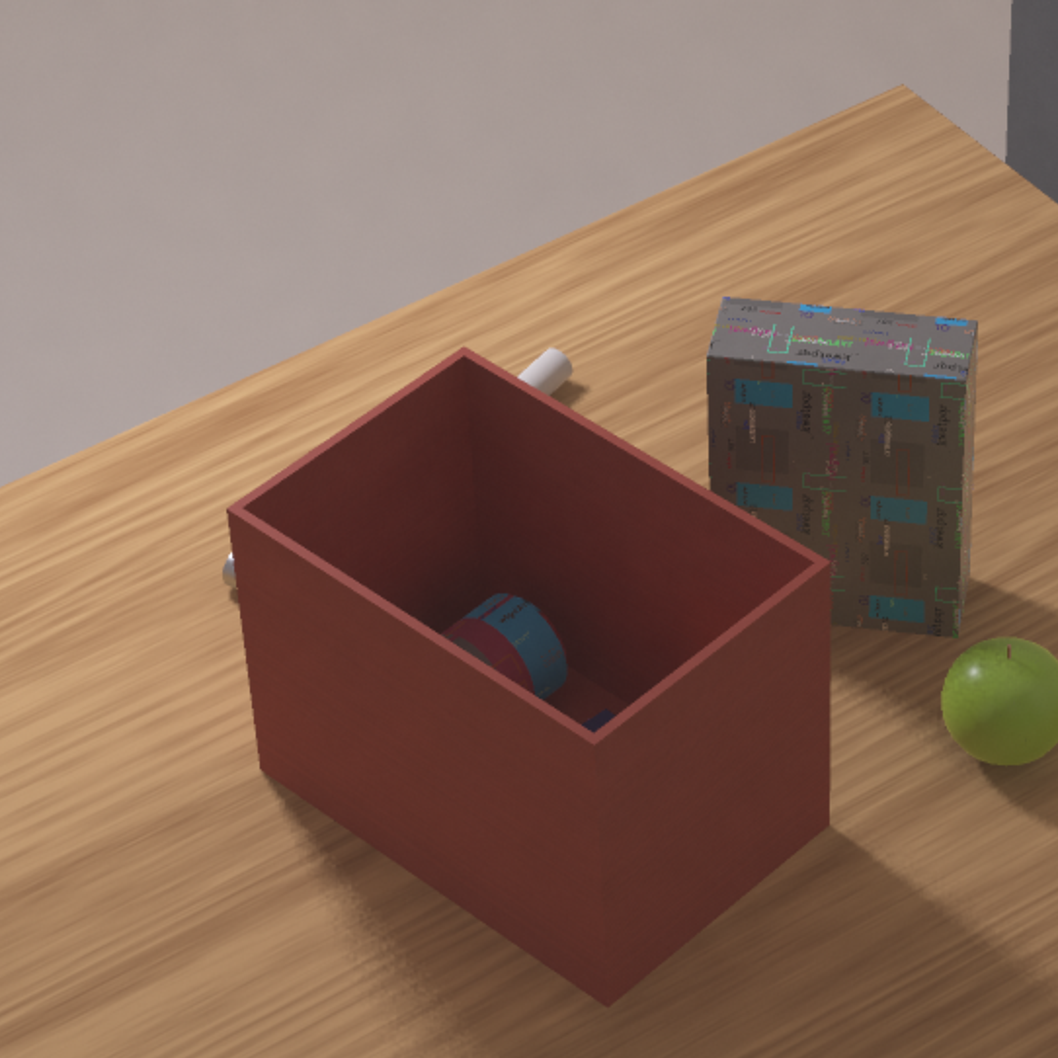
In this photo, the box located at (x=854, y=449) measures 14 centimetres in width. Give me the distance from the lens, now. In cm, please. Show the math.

Actual span = 14.0 cm (as stated)
Edge pixels: (708, 461), (972, 472)
Span in the image = sqrt((972 - 708)^2 + (472 - 461)^2) = 264 px
Focal length: about 4150 px
Distance = focal length * actual span / span in the image = 4150 * 14.0 / 264 = 220.1 cm
